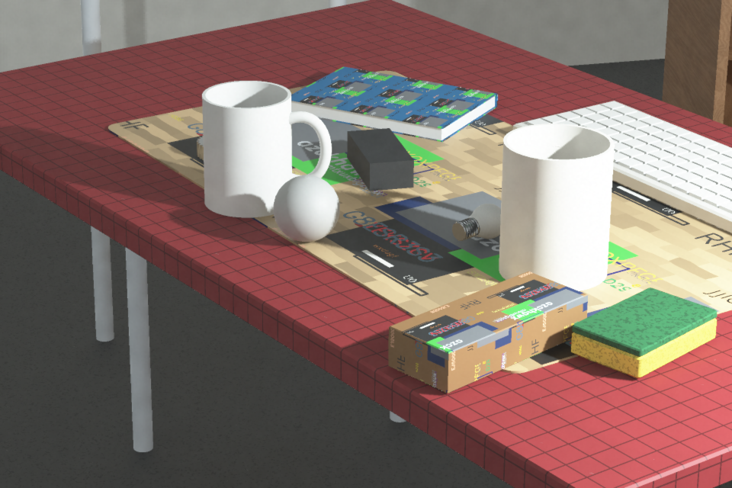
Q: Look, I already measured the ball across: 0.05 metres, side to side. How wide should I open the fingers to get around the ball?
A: 0.05 metres
